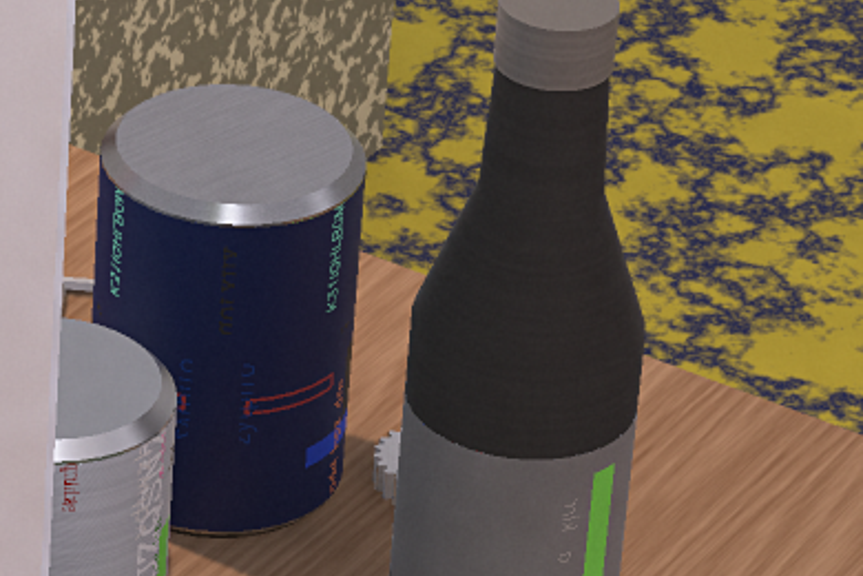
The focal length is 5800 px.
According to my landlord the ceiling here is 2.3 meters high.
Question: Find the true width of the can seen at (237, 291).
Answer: 0.07 meters

